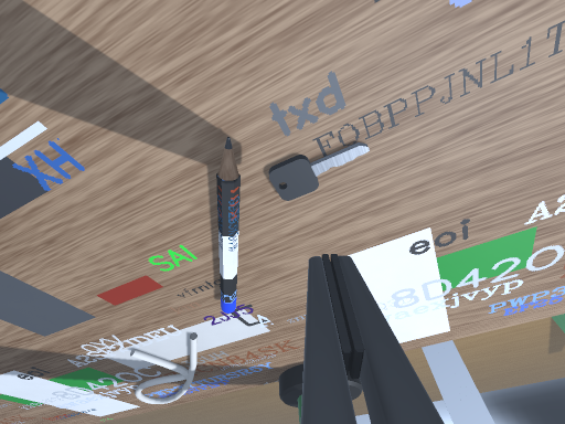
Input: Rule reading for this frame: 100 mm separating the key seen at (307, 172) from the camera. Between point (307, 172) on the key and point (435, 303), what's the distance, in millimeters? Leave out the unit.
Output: 136
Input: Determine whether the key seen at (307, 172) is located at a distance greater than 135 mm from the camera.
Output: Nope
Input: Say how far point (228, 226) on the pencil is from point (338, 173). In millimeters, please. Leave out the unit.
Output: 47
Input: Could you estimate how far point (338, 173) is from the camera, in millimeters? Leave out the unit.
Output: 105
